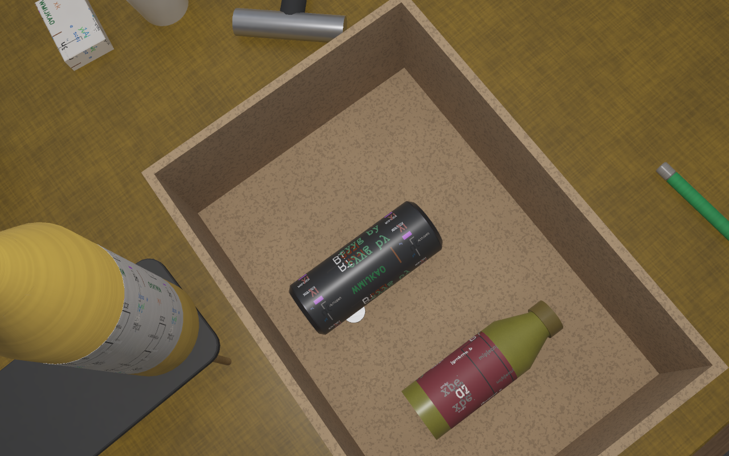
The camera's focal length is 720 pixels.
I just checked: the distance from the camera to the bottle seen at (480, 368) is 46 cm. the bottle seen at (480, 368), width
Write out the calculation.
Distance from the camera ≈ 46.0 cm, as given
Opposite edges: (468, 340), (504, 387)
Span in pixels = √((504 - 468)² + (387 - 340)²) = 59 px
Physical span = distance from the camera × span in pixels / focal length = 46.0 × 59 / 720 = 3.8 cm
